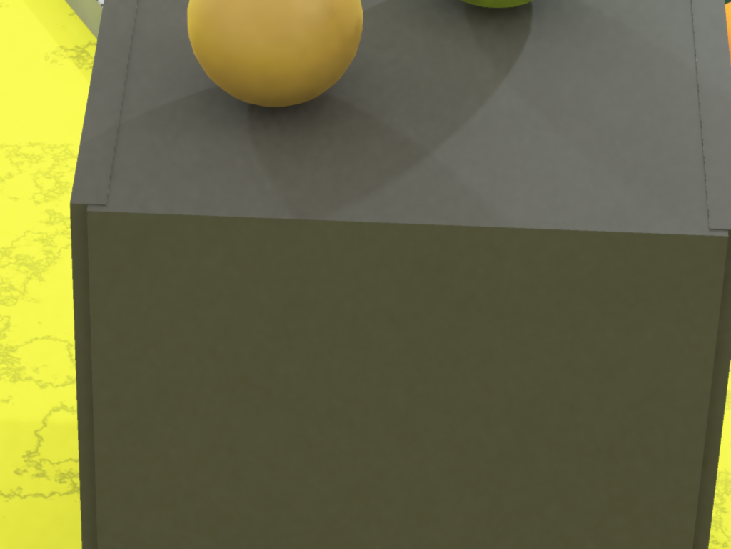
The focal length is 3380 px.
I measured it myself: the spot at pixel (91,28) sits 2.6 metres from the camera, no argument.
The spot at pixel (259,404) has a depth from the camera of 1.8 metres.
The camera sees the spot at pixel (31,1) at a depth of 2.6 metres.
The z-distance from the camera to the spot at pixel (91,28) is 2.6 metres.
